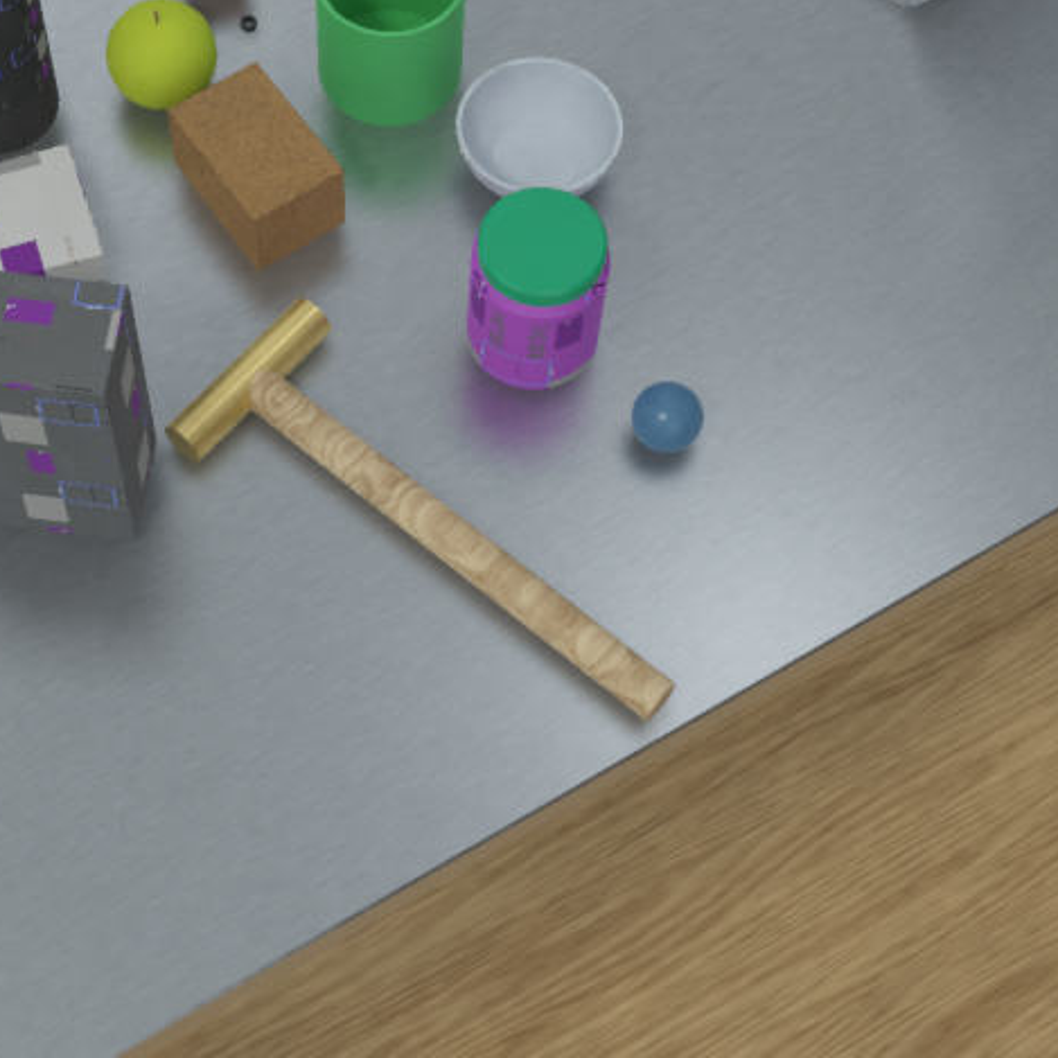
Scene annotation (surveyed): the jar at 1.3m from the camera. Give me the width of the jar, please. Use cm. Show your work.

Distance = 130.0 cm (from the question)
Endpoints: (471, 280), (603, 295)
Span in the image = √((603 − 471)² + (295 − 280)²) = 133 px
Focal length ≈ 2330 px
Physical span = distance × span in the image / focal length = 130.0 × 133 / 2330 = 7.4 cm
